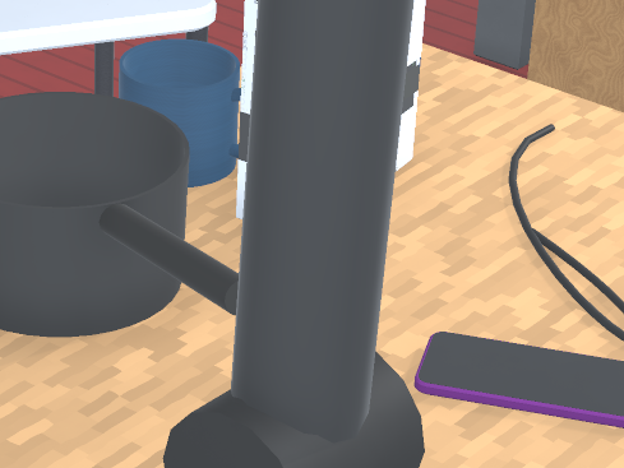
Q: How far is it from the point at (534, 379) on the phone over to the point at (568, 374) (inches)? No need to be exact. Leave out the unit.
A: 1
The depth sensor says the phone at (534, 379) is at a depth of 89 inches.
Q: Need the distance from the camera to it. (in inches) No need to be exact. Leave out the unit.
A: 89
